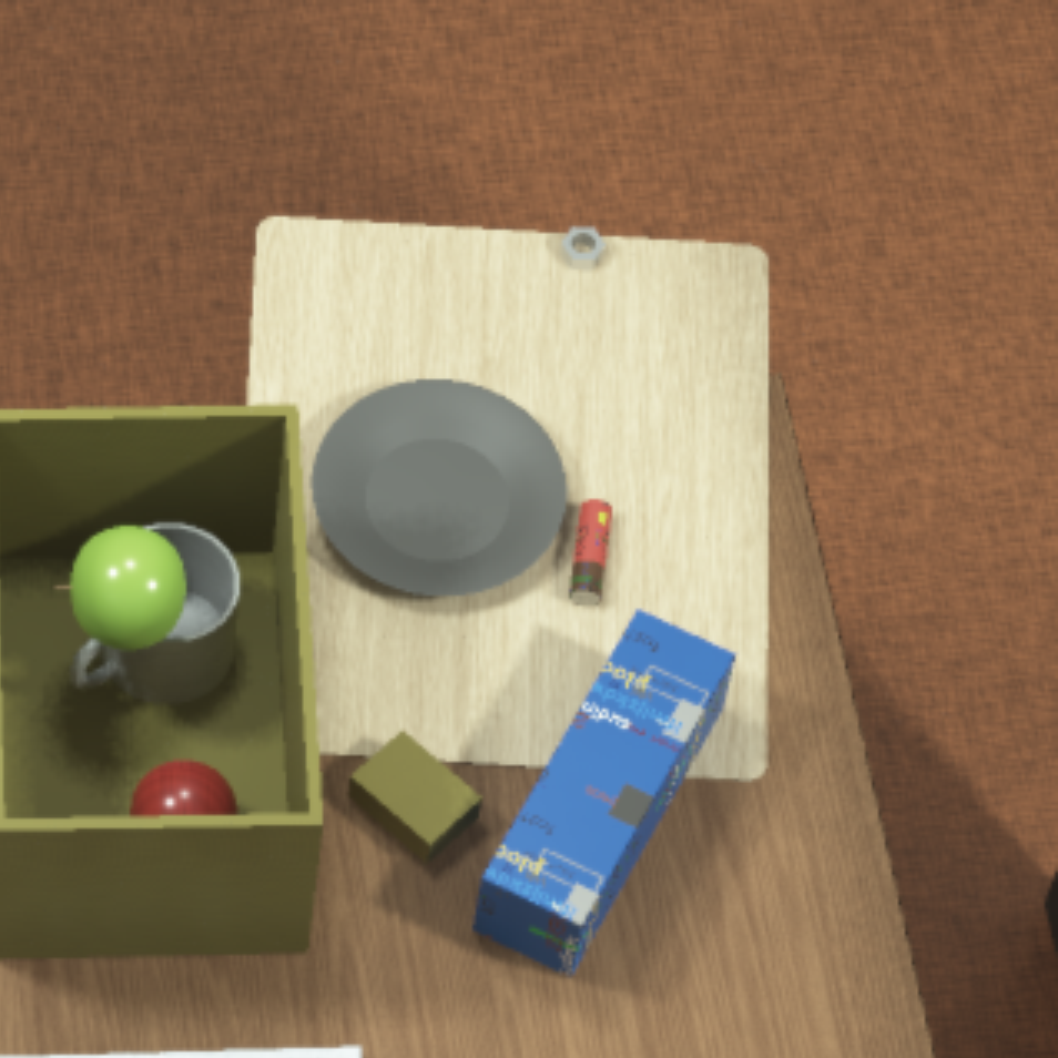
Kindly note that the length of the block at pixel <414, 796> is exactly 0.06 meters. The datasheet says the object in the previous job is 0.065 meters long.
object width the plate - 0.13 meters
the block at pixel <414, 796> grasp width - 0.04 meters
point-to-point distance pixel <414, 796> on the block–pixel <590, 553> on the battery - 0.17 meters
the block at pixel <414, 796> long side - 0.06 meters
